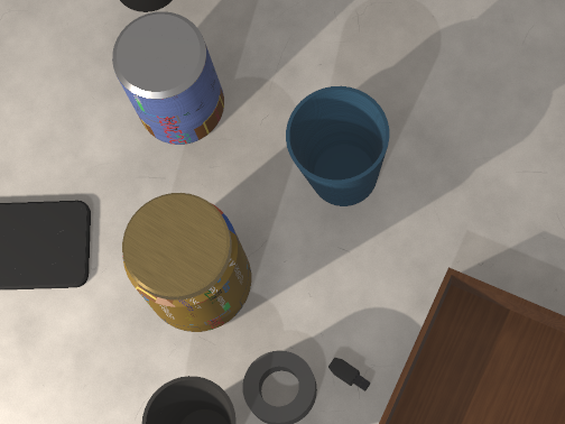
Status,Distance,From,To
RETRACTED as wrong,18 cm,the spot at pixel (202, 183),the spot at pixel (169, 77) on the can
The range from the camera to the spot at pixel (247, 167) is 113.8 cm.
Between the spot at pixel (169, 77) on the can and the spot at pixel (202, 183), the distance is 12.1 cm.
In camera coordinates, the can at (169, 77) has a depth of 104.9 cm.
